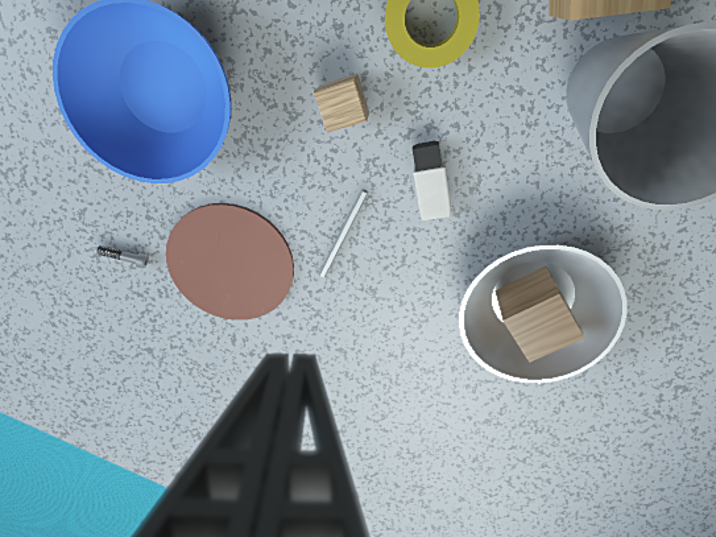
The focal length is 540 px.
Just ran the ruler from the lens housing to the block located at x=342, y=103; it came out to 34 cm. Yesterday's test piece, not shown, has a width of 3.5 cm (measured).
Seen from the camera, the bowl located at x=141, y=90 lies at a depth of 37 cm.
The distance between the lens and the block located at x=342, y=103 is 34 cm.
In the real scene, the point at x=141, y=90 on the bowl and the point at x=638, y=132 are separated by 32.8 cm, point to point.
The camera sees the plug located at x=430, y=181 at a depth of 37 cm.
